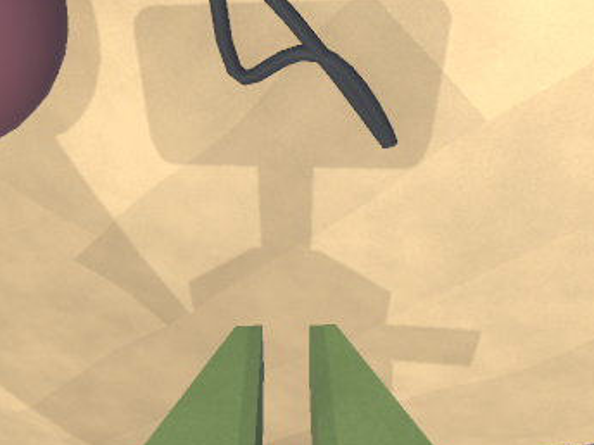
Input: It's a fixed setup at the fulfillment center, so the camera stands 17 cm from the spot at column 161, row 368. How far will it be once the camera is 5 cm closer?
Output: It works out to 12 cm.
